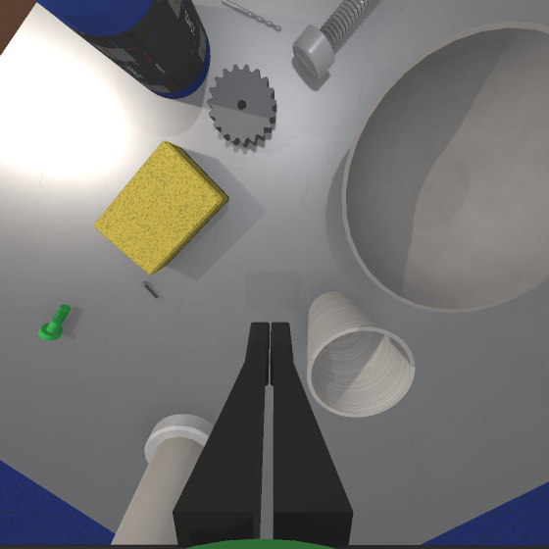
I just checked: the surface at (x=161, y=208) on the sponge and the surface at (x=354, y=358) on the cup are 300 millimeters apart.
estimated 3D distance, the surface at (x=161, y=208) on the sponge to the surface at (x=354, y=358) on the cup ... 300 millimeters
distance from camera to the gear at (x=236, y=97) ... 287 millimeters
